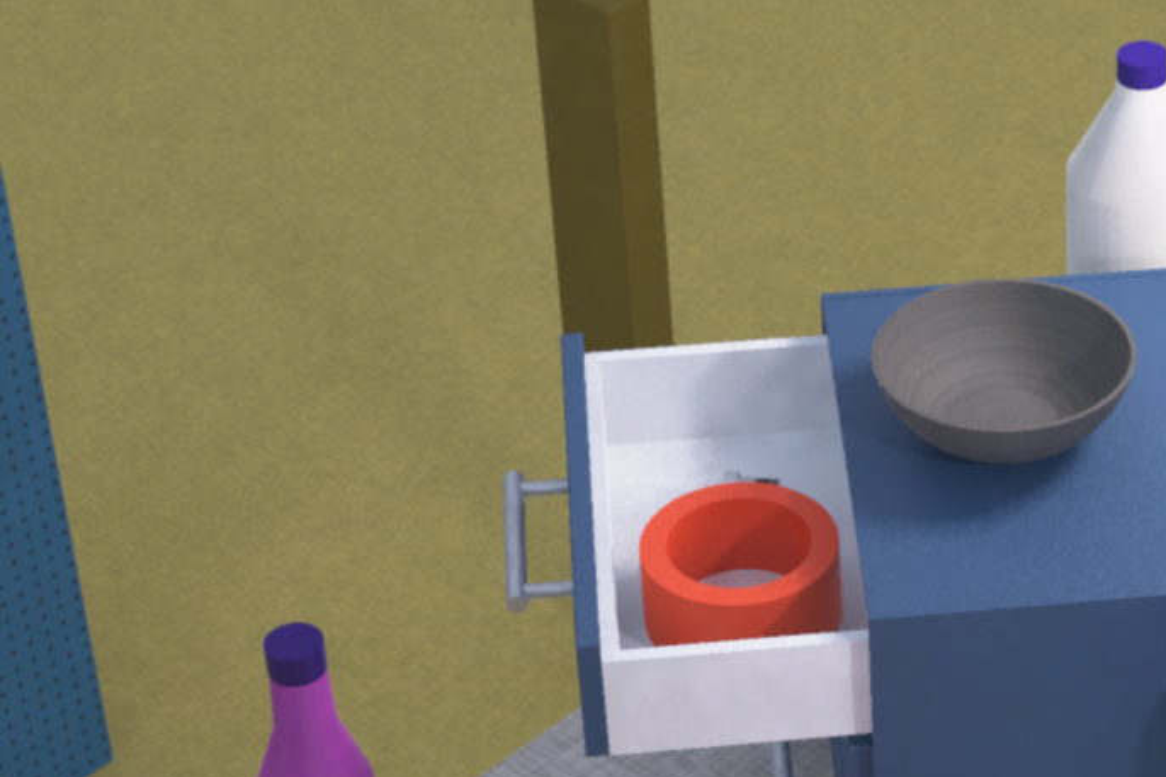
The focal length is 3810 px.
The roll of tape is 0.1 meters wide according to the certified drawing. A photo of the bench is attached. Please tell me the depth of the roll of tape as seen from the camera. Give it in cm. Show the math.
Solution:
True span ≈ 10.0 cm (as stated)
Edges: (641, 569), (838, 553)
Span in the image = sqrt((838 - 641)^2 + (569 - 553)^2) = 198 px
Depth = focal length * true span / span in the image = 3810 * 10.0 / 198 = 192.4 cm
